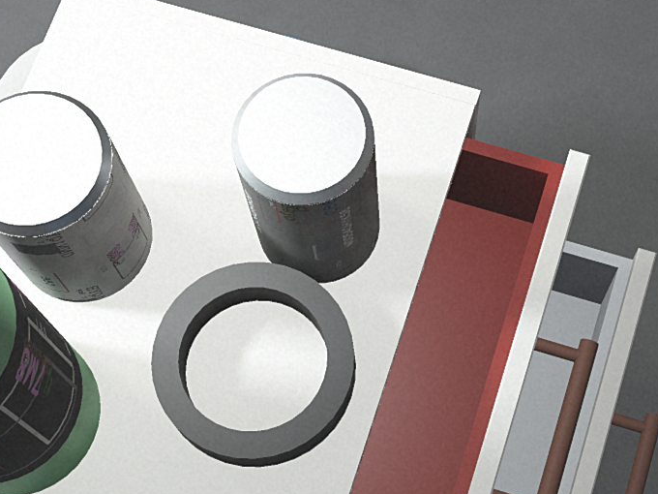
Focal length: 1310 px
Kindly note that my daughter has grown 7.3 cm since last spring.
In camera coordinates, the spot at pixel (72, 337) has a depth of 70.4 cm.
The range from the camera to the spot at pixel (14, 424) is 57.7 cm.
